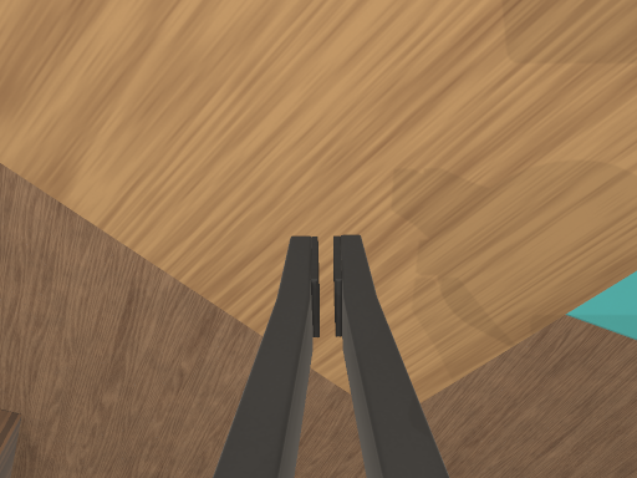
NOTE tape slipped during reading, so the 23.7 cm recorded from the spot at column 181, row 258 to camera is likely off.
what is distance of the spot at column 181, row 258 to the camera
Approximately 23.3 cm
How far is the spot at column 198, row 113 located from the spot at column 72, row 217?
Approximately 95.7 cm
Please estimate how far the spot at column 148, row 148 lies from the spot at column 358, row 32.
Approximately 9 cm
